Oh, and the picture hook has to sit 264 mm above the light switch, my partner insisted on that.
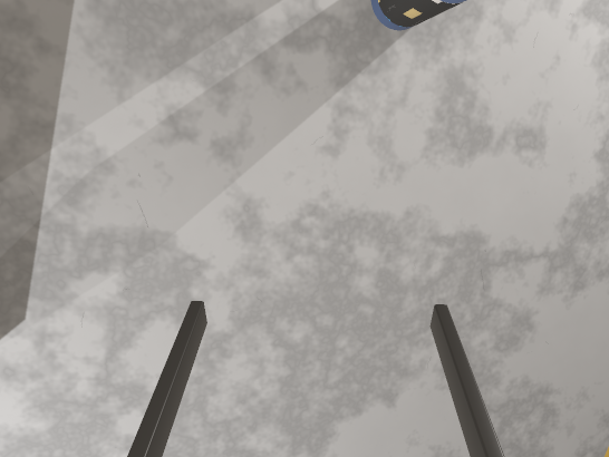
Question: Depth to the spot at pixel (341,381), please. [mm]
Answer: 439 mm

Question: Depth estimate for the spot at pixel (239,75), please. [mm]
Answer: 343 mm

